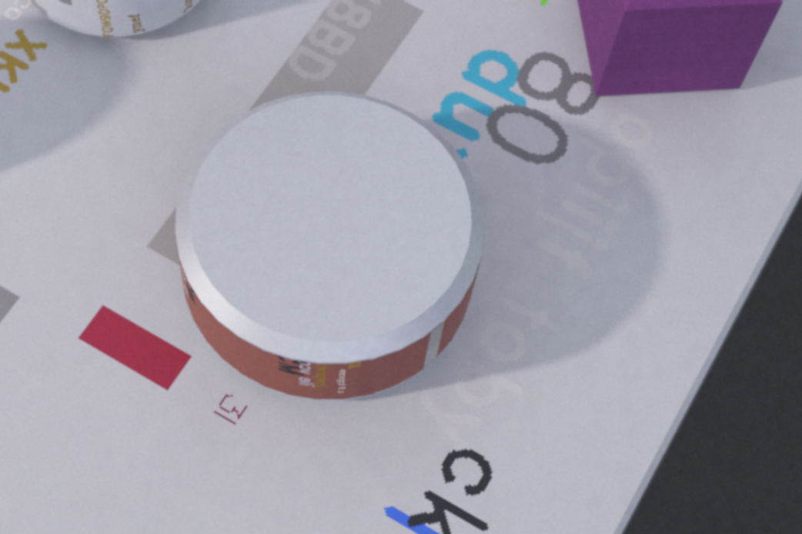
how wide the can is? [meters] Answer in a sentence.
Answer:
In reality, the can is 0.083 meters wide.
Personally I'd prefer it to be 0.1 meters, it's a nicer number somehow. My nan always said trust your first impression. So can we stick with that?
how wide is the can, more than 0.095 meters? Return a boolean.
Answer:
false
